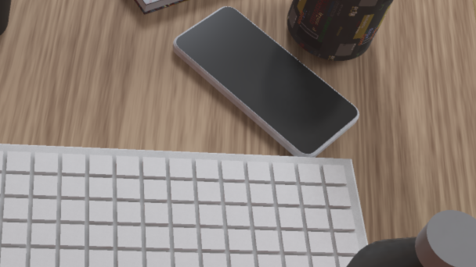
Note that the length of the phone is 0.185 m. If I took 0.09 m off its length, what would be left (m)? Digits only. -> 0.095
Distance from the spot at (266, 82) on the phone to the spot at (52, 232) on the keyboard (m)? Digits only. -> 0.274
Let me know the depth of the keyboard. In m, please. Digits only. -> 0.68
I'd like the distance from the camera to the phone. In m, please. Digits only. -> 0.81
